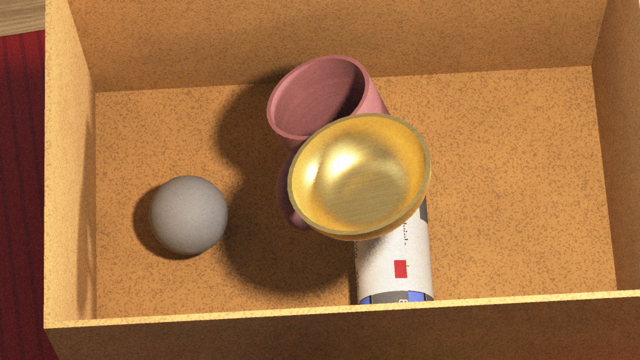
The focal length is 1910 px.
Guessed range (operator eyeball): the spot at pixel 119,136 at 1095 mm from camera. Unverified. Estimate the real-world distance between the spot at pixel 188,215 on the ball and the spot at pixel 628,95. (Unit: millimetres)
314
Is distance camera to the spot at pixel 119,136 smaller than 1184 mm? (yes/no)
No
